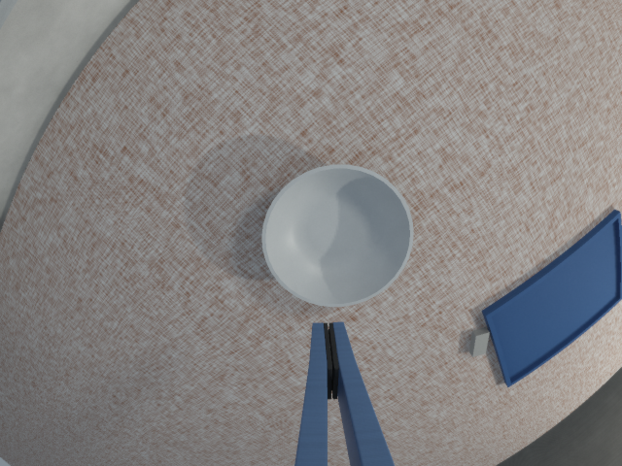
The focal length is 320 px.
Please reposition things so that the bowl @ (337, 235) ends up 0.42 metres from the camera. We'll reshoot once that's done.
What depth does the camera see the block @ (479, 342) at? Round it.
0.32 metres
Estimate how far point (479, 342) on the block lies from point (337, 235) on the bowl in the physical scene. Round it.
0.21 metres
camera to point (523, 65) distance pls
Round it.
0.23 metres
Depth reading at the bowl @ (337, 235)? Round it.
0.28 metres
